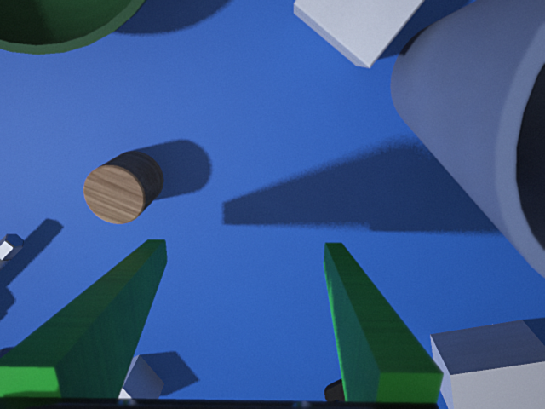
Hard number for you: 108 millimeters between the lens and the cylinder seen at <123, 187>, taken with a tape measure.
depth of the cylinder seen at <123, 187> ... 108 millimeters
